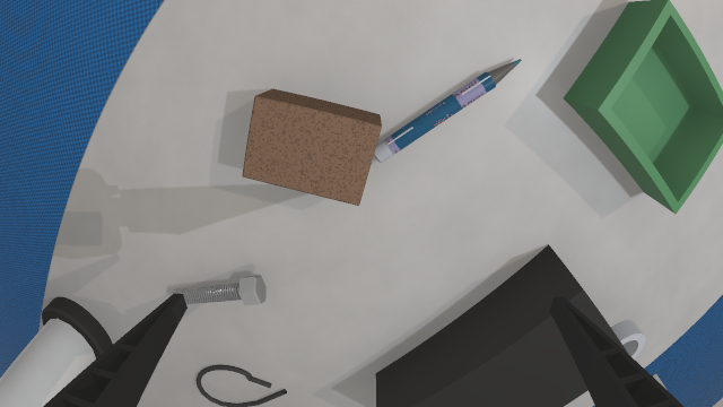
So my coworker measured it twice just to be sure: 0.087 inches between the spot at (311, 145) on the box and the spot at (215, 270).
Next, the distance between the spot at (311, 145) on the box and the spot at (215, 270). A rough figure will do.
Roughly 5 inches. The 0.087 inches figure must have the wrong number or unit.
